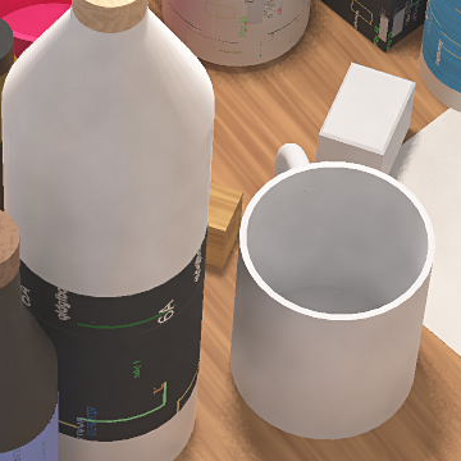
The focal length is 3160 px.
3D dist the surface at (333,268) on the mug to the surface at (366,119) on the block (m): 0.08
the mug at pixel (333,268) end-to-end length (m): 0.13
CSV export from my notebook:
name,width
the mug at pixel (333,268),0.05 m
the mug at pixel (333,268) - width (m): 0.05
